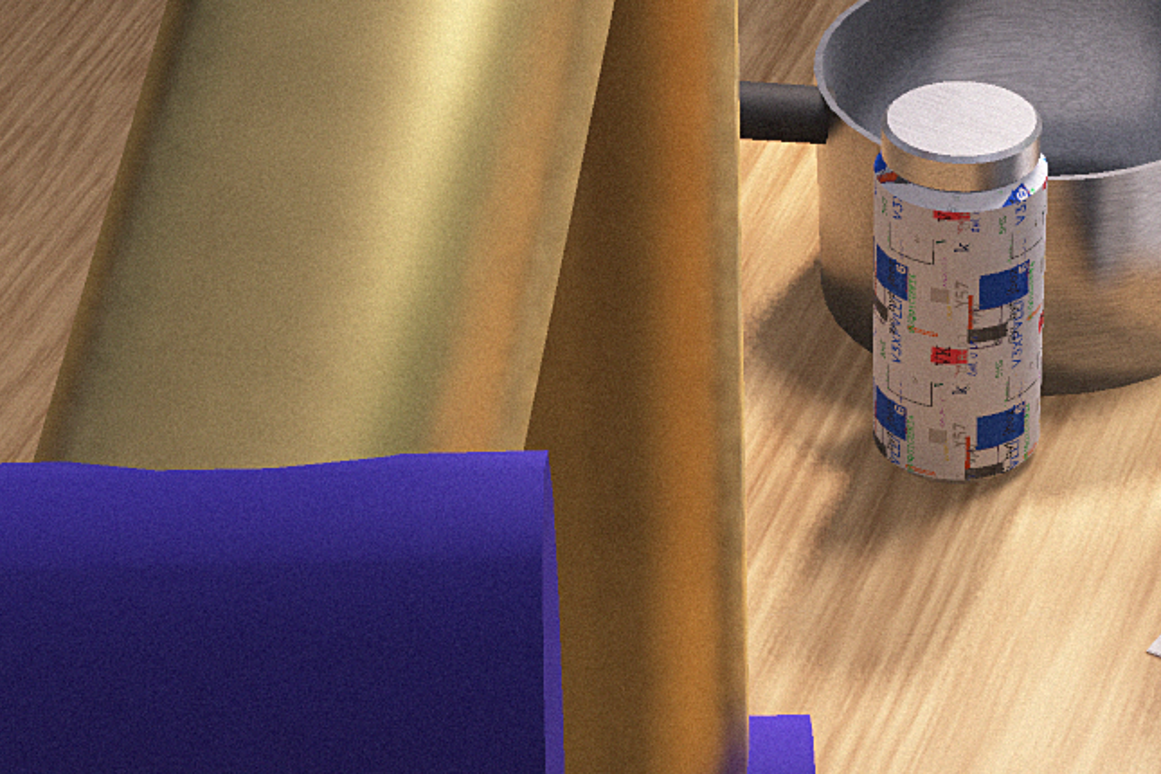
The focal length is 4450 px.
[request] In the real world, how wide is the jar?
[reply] I'd put it at 0.06 m.
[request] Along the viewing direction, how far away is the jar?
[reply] Approximately 1.57 m.
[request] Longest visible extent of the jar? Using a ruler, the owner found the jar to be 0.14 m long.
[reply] It's 0.14 m.
